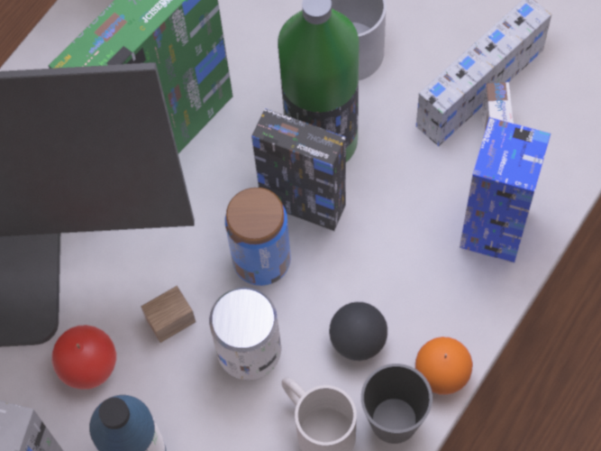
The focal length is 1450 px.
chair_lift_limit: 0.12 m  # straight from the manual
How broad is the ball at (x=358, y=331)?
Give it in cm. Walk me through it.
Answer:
Distance from the camera ≈ 161.4 cm
Opposite edges: (337, 310), (379, 351)
Span in pixels = √((379 − 337)² + (351 − 310)²) = 59 px
Physical span = distance from the camera × span in pixels / focal length = 161.4 × 59 / 1450 = 6.6 cm
